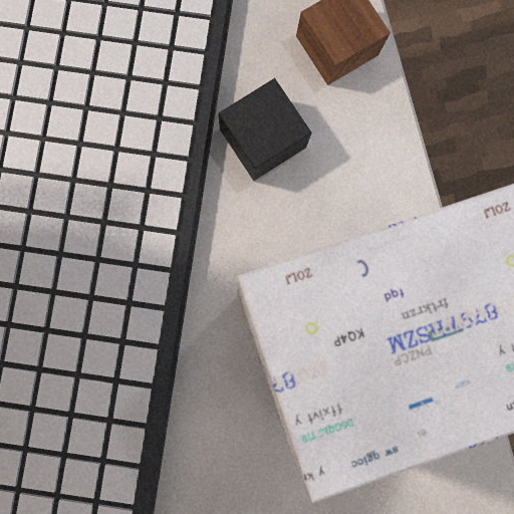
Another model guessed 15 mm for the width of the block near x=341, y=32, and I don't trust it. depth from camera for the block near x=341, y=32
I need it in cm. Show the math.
True size ≈ 4.2 cm
Opposite edges: (307, 53), (376, 11)
Size in the image = √((376 - 307)² + (53 - 11)²) = 81 px
Focal length ≈ 750 px
Distance from the camera = focal length × true size / size in the image = 750 × 4.2 / 81 = 38.9 cm
